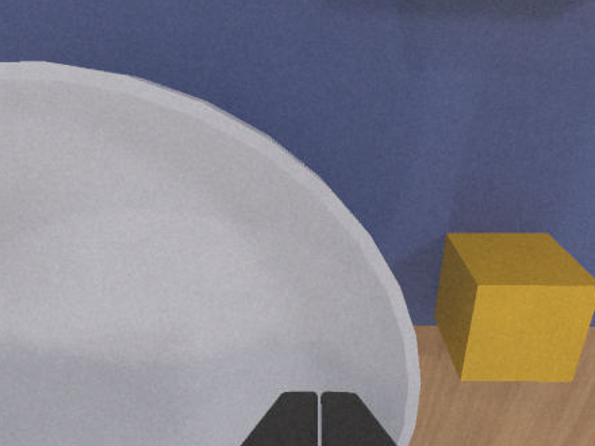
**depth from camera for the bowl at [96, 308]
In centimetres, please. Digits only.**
16.3

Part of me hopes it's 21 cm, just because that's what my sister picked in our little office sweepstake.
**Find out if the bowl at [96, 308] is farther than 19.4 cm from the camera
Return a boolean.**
False

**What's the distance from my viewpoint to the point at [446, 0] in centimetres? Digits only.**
12.9

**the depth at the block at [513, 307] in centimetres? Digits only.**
12.9

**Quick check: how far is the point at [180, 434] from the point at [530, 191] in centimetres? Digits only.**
14.4

